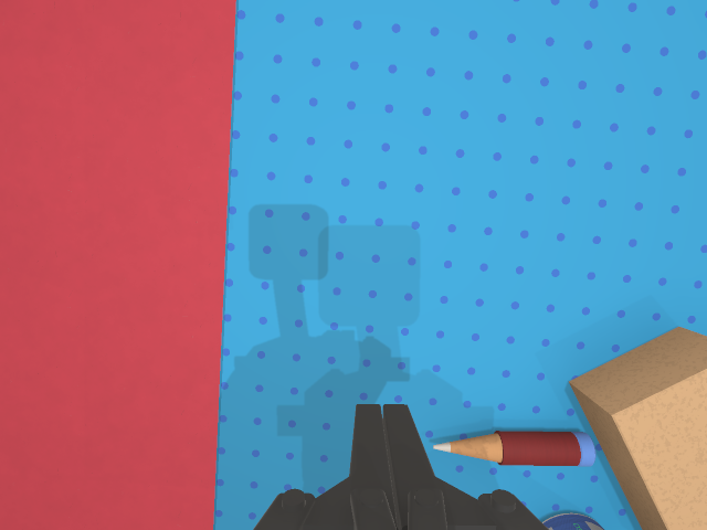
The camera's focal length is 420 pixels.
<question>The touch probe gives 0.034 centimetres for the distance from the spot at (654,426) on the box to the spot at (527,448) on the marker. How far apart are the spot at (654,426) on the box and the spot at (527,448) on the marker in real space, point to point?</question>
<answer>I think there's been a mix-up: it looks like 6.4 centimetres, not 0.034 centimetres.</answer>
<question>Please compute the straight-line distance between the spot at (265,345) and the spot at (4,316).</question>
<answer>131.1 centimetres</answer>
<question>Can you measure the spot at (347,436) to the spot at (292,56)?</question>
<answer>22.3 centimetres</answer>
